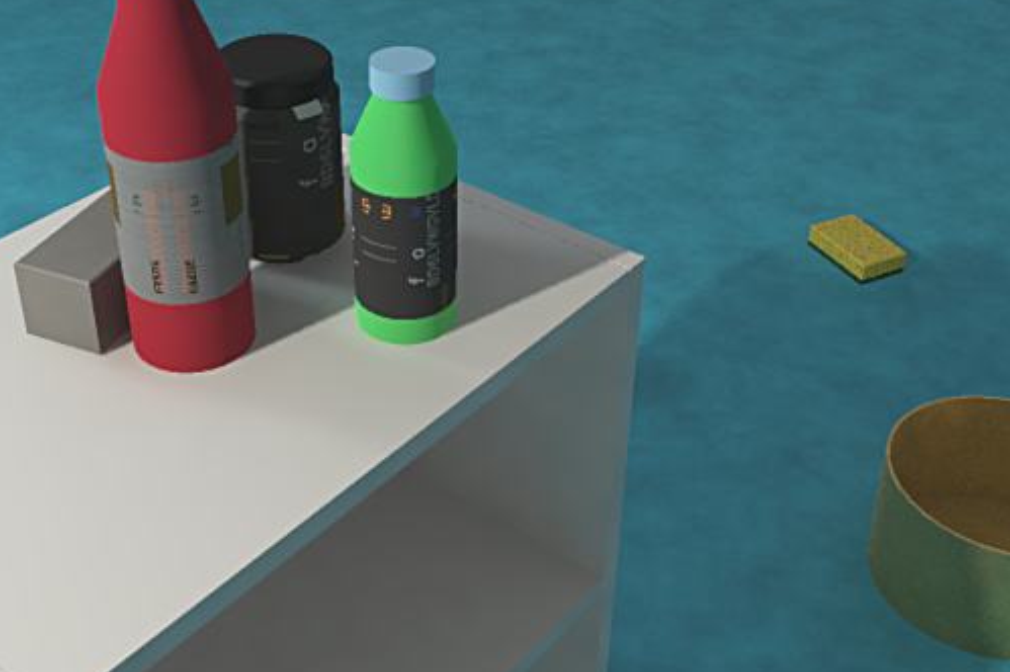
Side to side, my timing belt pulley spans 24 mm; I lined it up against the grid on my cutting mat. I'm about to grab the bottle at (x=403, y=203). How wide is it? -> 49 mm.
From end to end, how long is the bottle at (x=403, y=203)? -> 146 mm.
